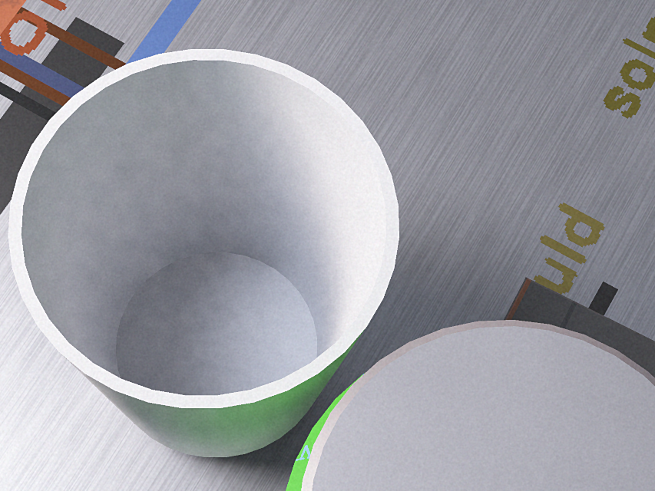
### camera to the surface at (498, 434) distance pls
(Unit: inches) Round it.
12 inches.

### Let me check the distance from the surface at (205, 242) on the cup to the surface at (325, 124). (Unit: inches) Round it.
3 inches.

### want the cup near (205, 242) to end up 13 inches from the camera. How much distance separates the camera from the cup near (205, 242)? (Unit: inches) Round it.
18 inches.

